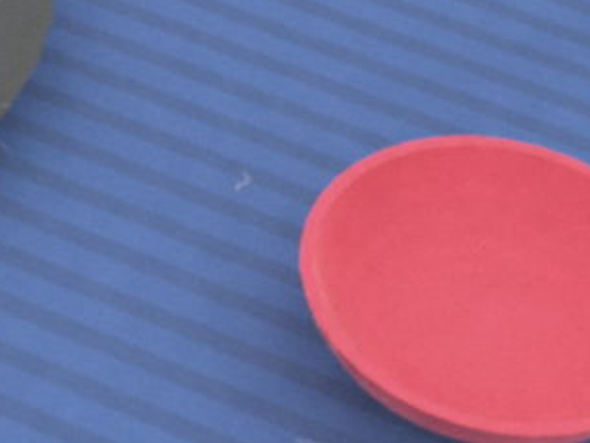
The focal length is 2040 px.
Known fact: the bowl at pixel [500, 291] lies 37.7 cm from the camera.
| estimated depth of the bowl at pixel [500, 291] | 37.7 cm. |
